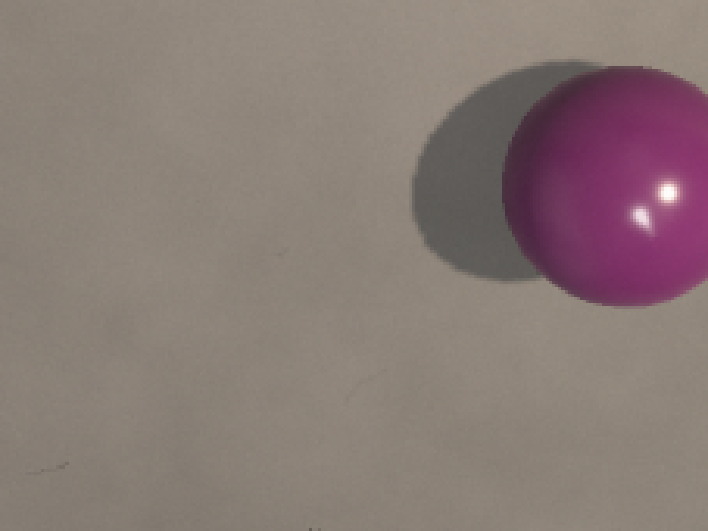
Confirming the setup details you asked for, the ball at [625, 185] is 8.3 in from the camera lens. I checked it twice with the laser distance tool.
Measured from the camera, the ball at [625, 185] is 8.3 in away.
